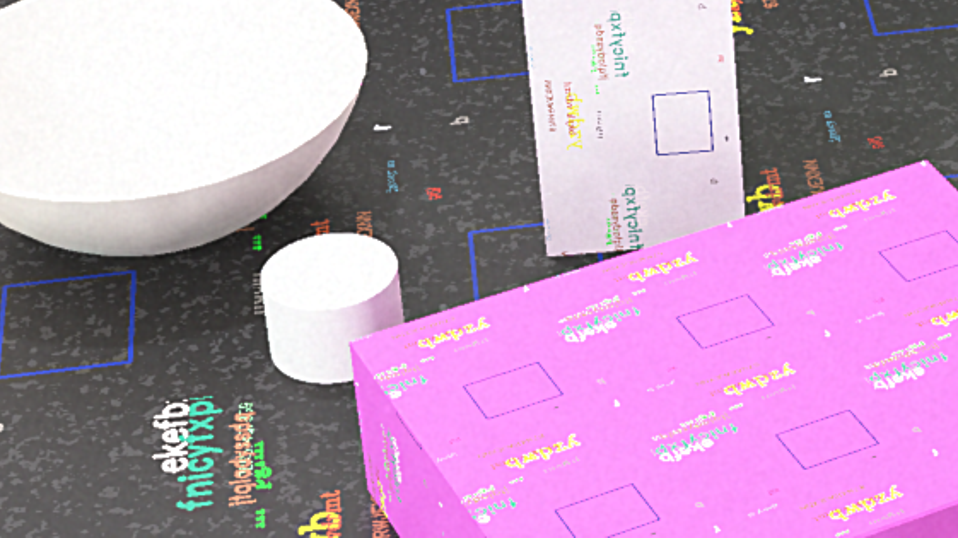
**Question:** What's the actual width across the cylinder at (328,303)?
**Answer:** 41 mm.

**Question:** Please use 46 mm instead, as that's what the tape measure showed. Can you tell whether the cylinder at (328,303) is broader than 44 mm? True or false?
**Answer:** True.

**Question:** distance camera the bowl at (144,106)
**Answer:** 1489 mm.

